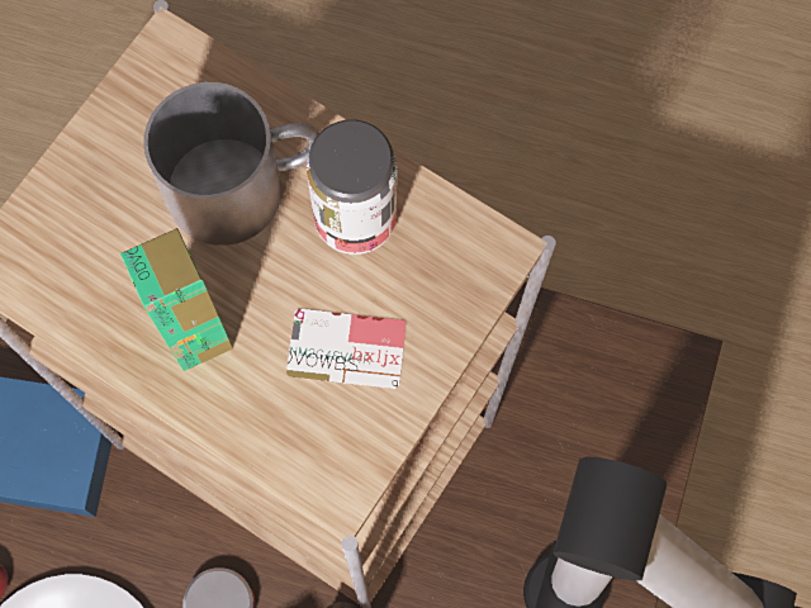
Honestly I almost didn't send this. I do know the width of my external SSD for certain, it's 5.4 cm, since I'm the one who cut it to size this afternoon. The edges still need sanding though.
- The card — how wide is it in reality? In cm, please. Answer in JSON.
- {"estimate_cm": 5.2}
